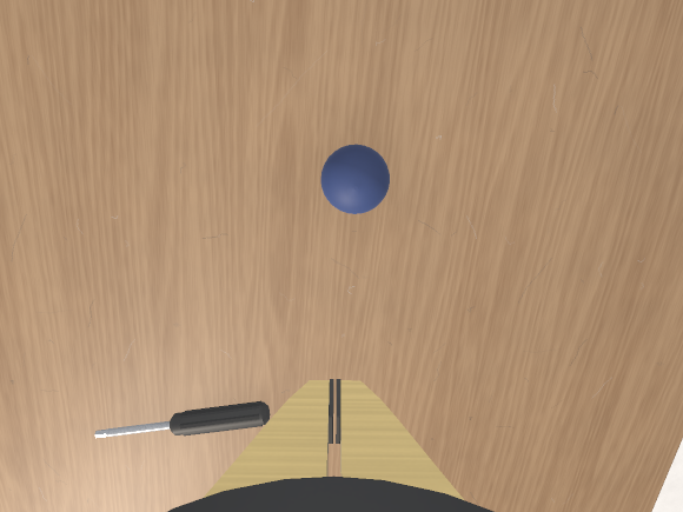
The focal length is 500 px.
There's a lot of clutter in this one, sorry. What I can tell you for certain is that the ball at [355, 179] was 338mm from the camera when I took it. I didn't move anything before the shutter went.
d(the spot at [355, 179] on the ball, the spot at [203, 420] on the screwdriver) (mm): 272
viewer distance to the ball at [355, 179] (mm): 338
